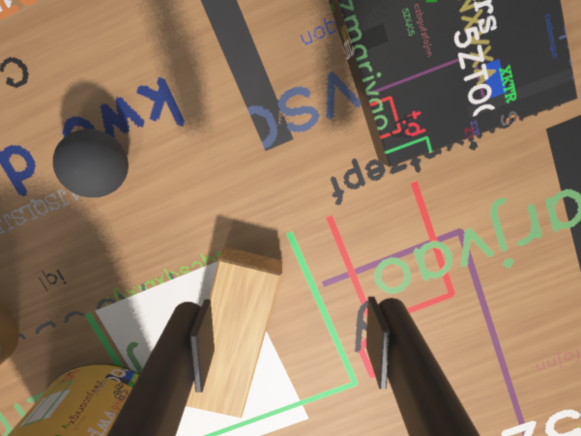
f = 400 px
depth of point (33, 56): 18.1 centimetres
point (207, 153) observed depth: 19.3 centimetres
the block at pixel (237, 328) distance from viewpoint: 19.6 centimetres
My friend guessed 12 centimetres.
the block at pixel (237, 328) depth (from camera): 19.6 centimetres
